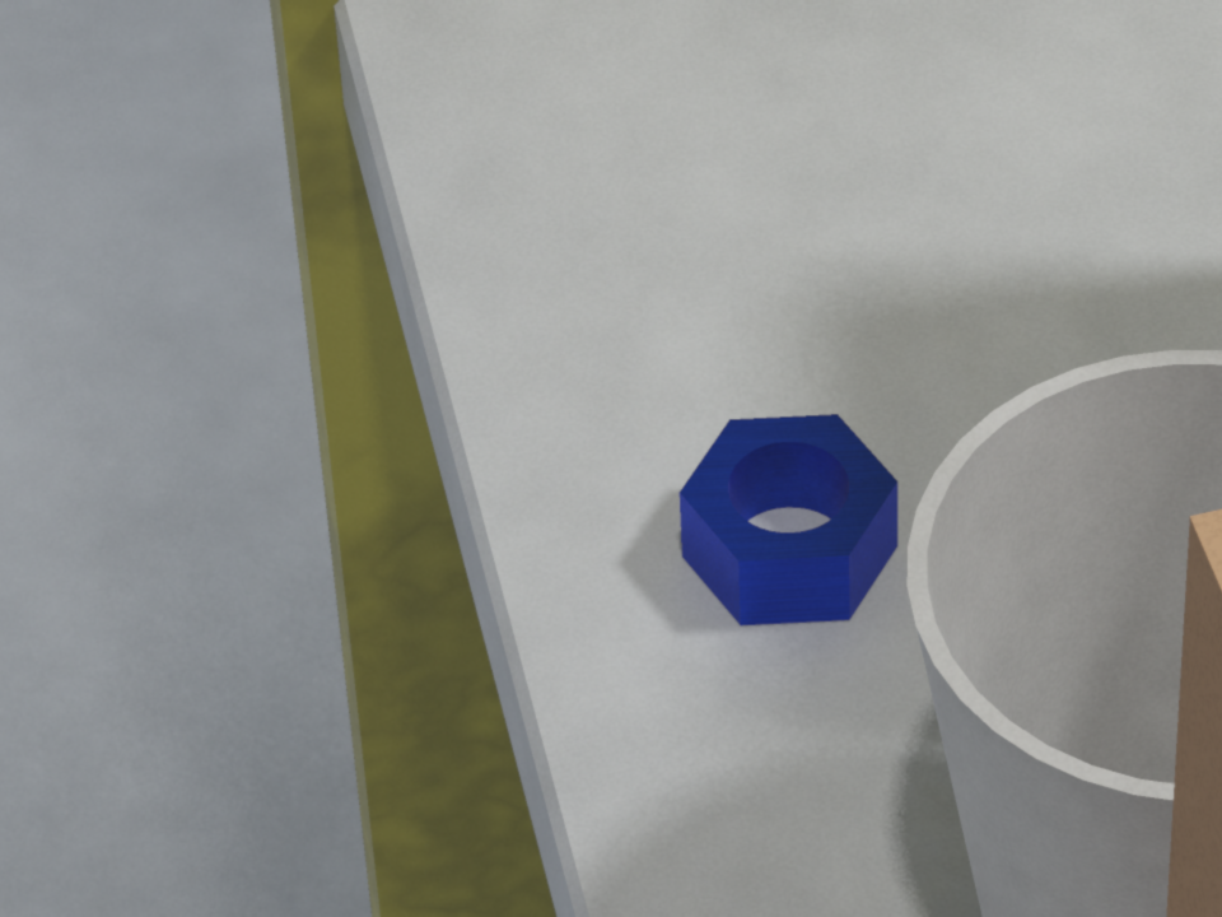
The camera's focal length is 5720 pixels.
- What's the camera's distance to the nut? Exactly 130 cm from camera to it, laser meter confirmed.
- 130 cm.
